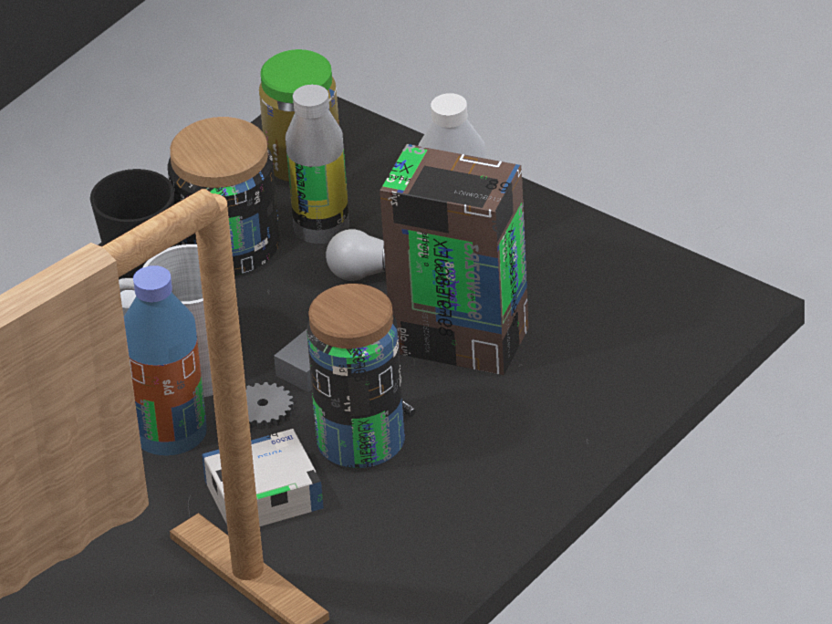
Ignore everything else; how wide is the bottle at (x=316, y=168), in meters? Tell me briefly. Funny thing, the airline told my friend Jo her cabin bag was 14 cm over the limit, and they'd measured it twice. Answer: 0.05 metres or so.
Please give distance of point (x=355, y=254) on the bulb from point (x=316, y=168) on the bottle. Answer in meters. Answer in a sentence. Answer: My estimate is 0.08 metres.
